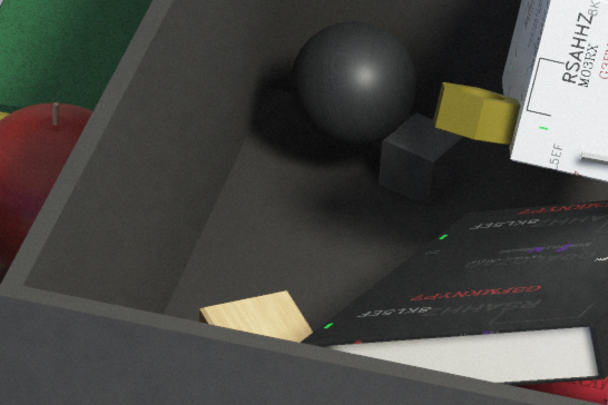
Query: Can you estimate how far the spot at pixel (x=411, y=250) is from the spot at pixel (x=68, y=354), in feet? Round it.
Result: 1 ft.
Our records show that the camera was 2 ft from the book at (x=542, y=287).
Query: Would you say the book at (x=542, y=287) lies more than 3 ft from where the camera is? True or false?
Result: False.
